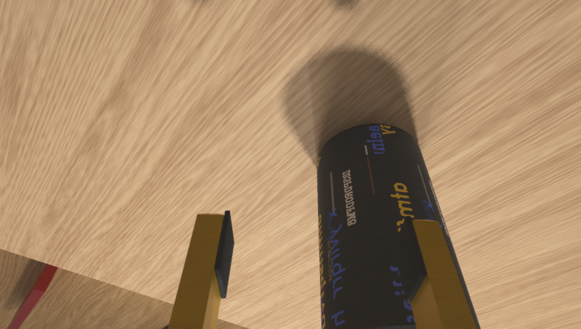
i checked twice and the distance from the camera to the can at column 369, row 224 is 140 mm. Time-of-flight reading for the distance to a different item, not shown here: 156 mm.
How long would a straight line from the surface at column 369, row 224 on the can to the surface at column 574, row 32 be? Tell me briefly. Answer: Straight line: 118 mm.
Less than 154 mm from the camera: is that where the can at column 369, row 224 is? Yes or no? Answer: Yes.
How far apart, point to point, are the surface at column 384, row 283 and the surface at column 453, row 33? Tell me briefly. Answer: 107 mm
